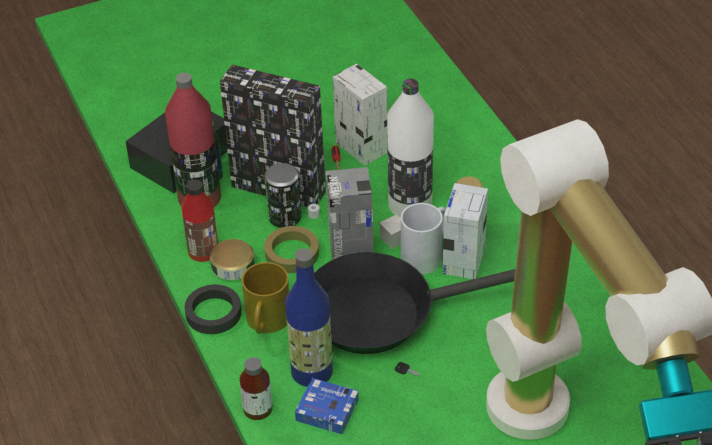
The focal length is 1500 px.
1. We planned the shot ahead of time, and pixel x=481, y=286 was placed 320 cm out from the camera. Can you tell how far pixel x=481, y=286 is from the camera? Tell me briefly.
Measured from the camera, pixel x=481, y=286 is 320 cm away.
